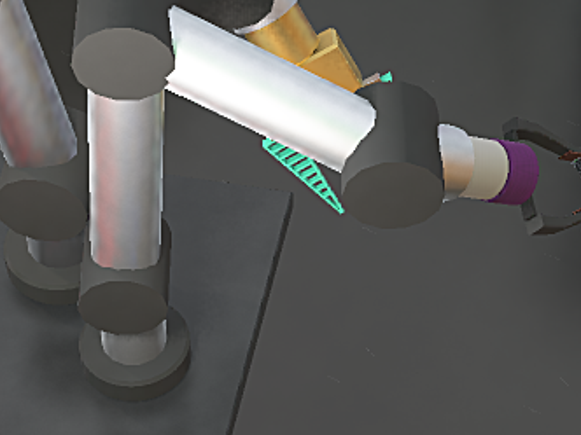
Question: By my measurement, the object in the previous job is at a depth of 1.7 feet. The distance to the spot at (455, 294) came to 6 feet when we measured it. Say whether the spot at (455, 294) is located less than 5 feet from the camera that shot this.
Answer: no

